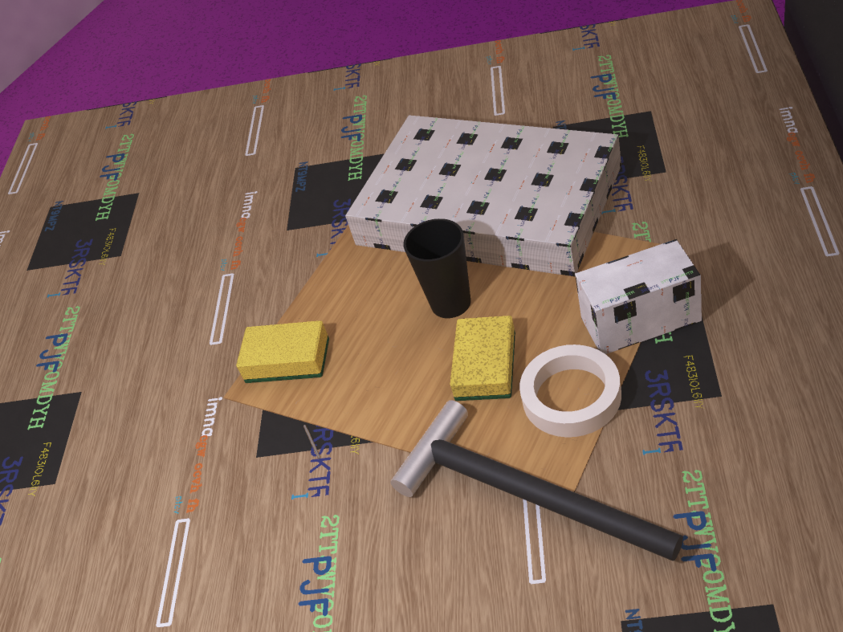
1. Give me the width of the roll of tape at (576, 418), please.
about 10.5 centimetres
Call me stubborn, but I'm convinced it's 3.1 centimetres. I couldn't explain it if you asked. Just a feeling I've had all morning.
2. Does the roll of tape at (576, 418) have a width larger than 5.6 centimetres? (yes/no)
yes
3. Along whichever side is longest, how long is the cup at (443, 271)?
about 11.5 centimetres
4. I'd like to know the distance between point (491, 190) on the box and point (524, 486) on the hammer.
about 41.7 centimetres
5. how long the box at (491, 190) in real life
about 30.3 centimetres
